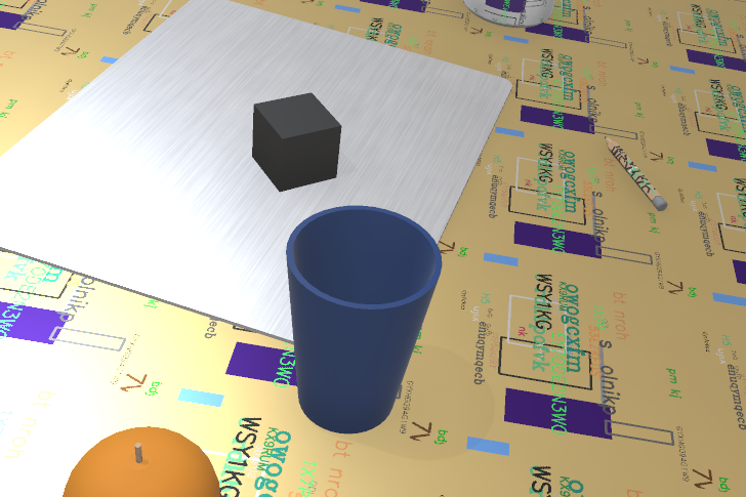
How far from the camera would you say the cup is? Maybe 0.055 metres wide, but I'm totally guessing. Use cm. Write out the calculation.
Physical size ~ 6.3 cm
Endpoints: (292, 324), (425, 313)
Apparent size = sqrt((425 - 292)**2 + (324 - 313)**2) = 133 px
Focal length ~ 960 px
Depth = focal length * physical size / apparent size = 960 * 6.3 / 133 = 45.5 cm
